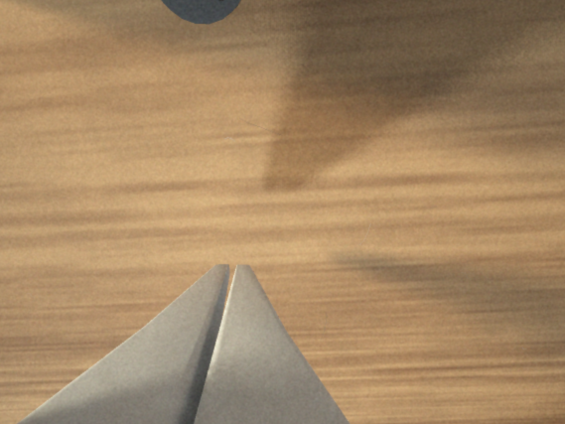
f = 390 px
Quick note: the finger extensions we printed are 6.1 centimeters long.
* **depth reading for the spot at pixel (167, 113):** 12.4 centimeters
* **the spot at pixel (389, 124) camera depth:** 12.3 centimeters
